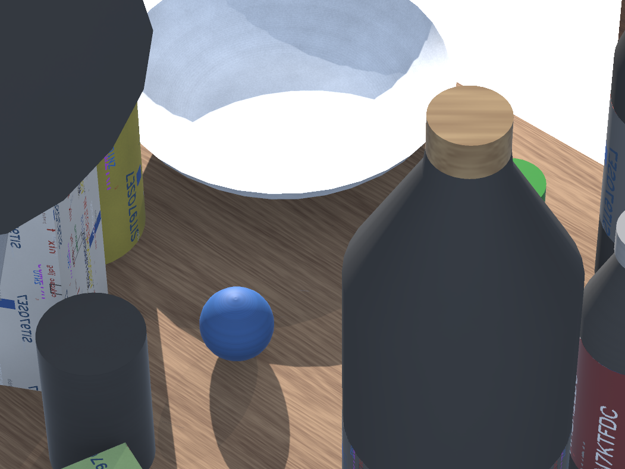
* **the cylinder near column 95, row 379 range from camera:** 1201 mm
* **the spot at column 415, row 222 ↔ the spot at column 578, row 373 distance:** 240 mm
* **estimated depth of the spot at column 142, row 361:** 1215 mm
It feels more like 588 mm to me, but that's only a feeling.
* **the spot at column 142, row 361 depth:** 1215 mm
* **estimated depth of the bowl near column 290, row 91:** 1428 mm
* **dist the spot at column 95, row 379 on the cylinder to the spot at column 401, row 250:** 247 mm
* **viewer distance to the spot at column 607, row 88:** 2706 mm
